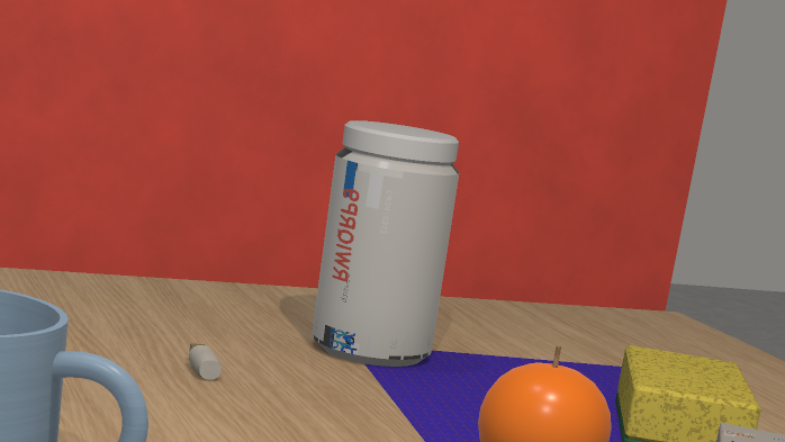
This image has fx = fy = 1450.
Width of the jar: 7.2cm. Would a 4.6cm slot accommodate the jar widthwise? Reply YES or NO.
NO
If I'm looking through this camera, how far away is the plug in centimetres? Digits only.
77.7
